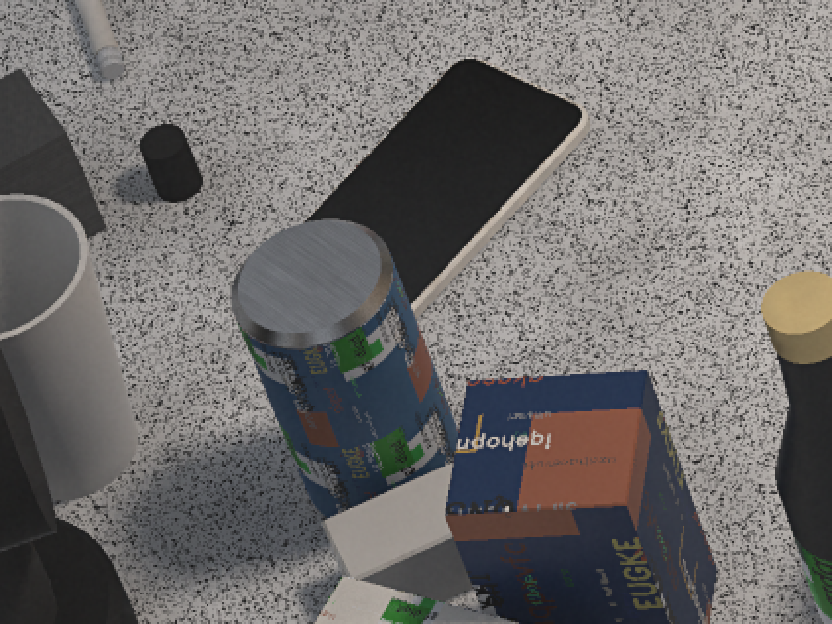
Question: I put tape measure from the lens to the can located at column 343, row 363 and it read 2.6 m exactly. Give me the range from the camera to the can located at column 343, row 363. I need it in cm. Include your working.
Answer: Distance from the camera = 260.0 cm (from the question)
So the depth is 260.0 cm.
